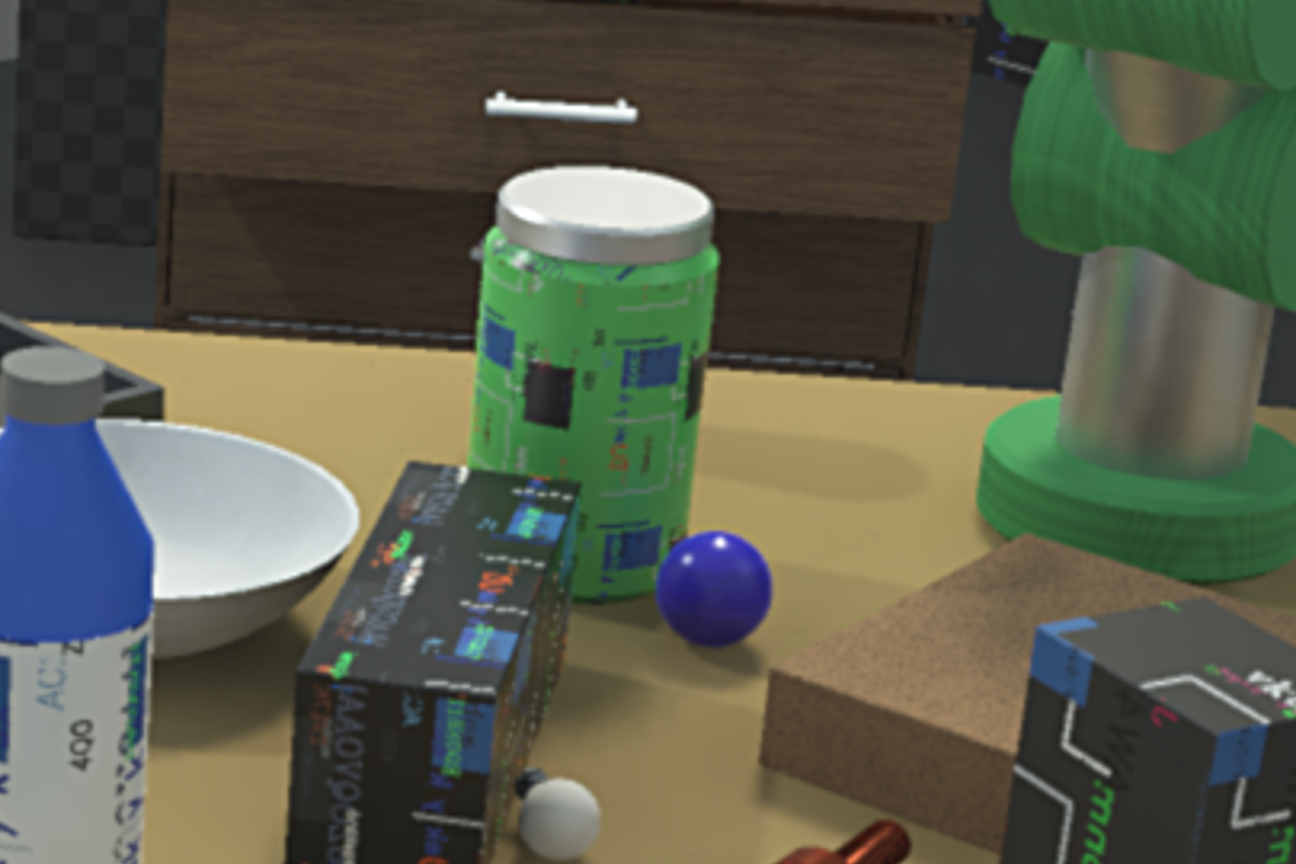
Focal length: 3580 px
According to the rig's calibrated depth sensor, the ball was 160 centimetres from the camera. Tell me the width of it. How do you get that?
Depth ≈ 160.0 cm (from the question)
Edge pixels: (657, 588), (772, 588)
Size in pixels = 772 - 657 = 115 px
Actual size = depth × size in pixels / focal length = 160.0 × 115 / 3580 = 5.1 cm
